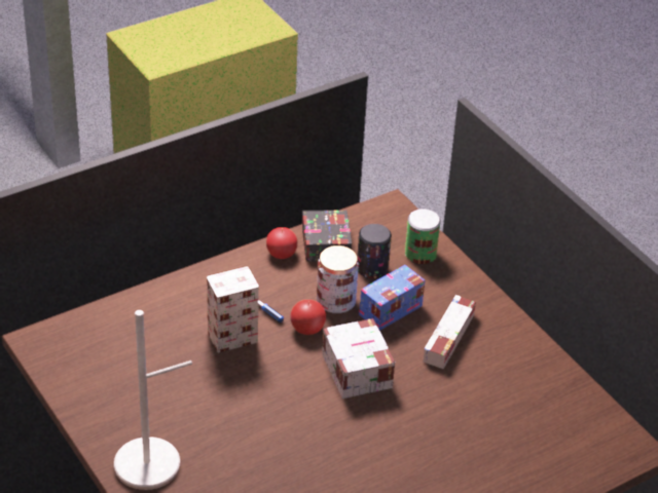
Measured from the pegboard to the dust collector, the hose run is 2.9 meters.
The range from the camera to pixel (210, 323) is 3.4 meters.
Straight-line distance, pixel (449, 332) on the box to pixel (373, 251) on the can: 0.27 meters.
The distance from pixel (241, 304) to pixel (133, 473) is 0.44 meters.
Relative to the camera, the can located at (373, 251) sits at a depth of 3.53 meters.
